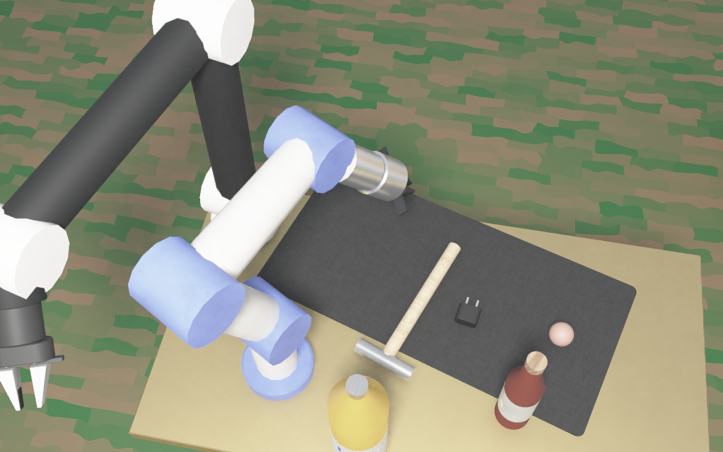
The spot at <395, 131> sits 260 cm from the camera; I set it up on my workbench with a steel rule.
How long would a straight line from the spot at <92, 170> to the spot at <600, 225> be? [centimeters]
Straight line: 179.5 cm.
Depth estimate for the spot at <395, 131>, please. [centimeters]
The stated value is 260 cm.
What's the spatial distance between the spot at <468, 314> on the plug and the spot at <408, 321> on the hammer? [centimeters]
Straight line: 10.9 cm.
